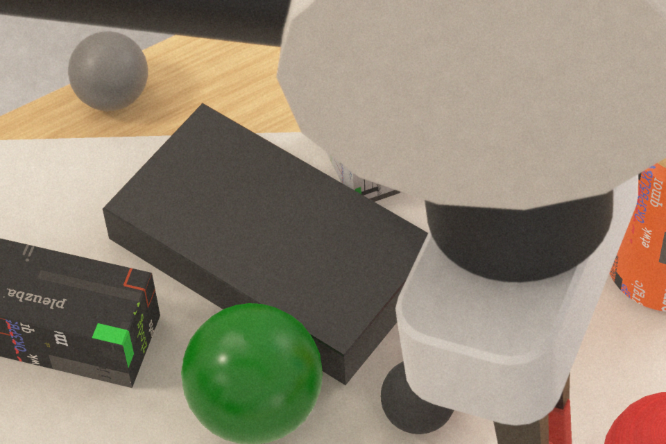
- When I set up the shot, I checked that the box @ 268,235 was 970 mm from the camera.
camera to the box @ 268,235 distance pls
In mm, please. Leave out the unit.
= 970
